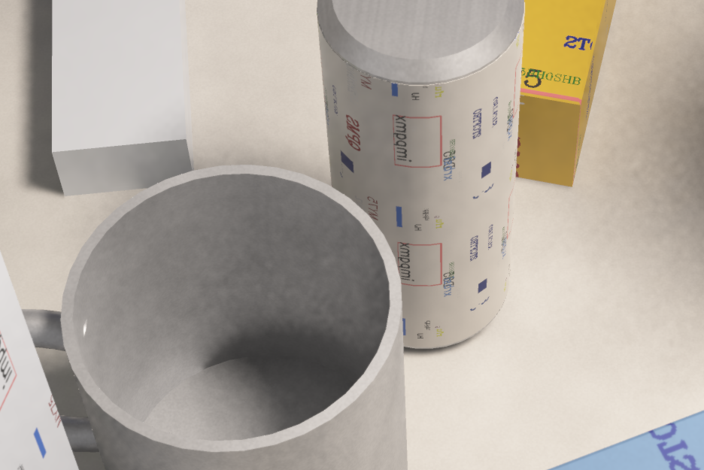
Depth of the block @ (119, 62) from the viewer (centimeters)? approx. 59.1 cm
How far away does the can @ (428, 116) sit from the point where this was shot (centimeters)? approx. 45.4 cm
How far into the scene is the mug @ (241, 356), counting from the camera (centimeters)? approx. 54.7 cm
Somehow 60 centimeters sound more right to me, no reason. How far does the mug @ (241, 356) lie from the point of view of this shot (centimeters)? approx. 54.7 cm
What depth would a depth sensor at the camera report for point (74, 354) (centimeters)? approx. 44.2 cm
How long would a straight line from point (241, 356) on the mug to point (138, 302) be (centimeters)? approx. 5.9 cm
